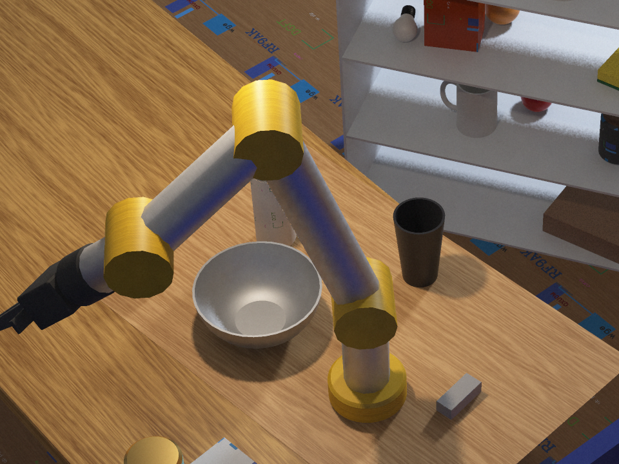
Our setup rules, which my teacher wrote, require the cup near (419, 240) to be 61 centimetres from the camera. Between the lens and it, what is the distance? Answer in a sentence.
The cup near (419, 240) is at a depth of 241 centimetres.

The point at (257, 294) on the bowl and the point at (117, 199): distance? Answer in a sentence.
A string stretched from the point at (257, 294) on the bowl to the point at (117, 199) would measure 27 centimetres.

